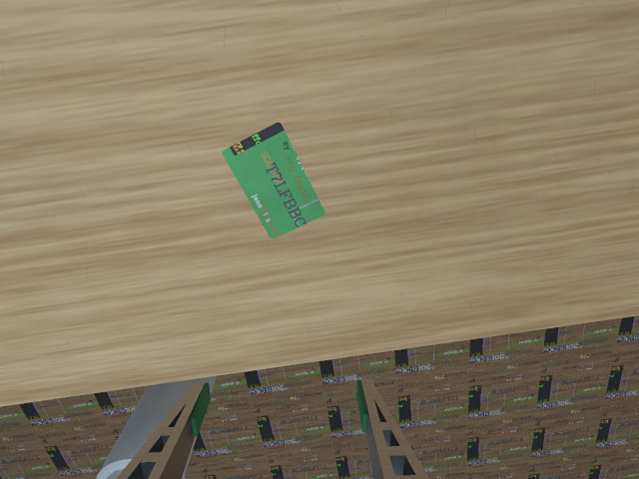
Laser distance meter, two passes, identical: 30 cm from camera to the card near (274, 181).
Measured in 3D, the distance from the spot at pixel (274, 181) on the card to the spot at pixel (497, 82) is 20.2 cm.
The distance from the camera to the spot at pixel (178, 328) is 34.9 cm.
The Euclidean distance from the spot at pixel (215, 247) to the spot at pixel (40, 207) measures 15.2 cm.
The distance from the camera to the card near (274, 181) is 30 cm.
